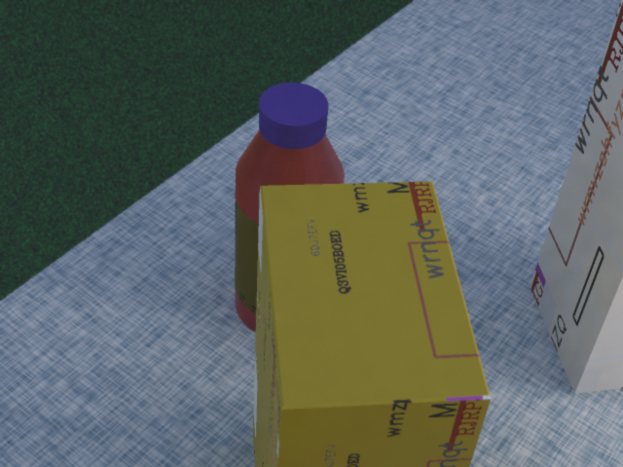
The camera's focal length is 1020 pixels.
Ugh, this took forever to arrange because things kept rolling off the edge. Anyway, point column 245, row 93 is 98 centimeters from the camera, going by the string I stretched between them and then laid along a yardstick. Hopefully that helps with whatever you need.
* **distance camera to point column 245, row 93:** 98 centimeters
